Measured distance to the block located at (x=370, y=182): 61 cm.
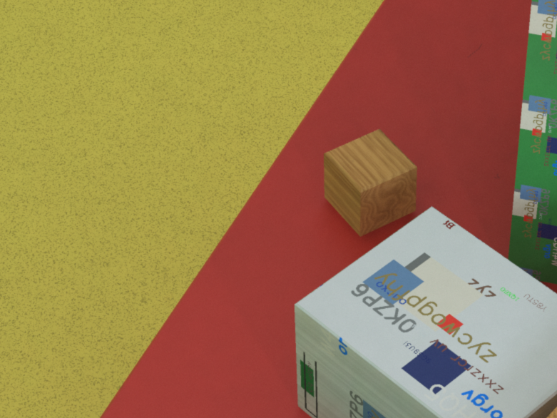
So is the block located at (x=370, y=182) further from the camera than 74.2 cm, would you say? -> no
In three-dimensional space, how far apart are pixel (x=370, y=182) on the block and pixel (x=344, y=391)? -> 9.7 cm
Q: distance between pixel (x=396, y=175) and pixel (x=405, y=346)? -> 10.6 cm
